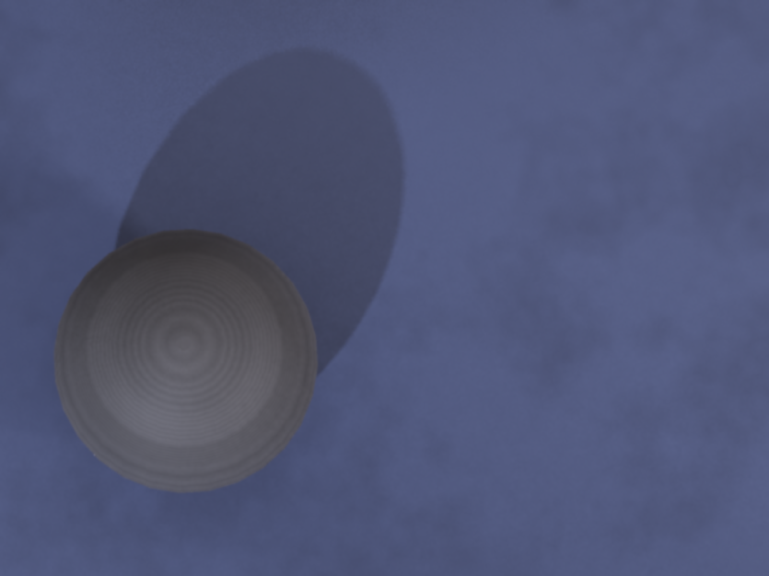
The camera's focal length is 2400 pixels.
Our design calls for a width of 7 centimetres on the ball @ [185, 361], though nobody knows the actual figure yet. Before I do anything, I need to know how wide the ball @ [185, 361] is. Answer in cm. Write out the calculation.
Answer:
Distance ≈ 48.3 cm
Endpoints: (64, 312), (307, 409)
Span in the image = √((307 − 64)² + (409 − 312)²) = 262 px
Actual span = distance × span in the image ÷ focal length = 48.3 × 262 ÷ 2400 = 5.3 cm
